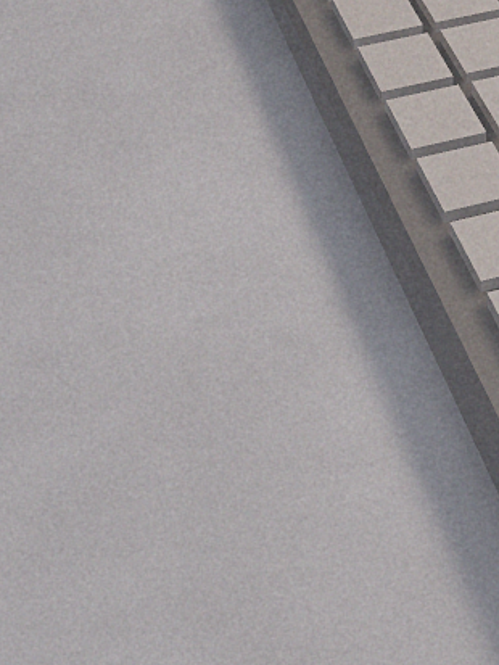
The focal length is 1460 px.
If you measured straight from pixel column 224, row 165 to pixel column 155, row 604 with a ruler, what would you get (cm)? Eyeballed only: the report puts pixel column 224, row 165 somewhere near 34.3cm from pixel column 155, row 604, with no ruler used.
Approximately 10.6cm.
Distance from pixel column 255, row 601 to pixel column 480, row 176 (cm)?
Approximately 9.4cm.
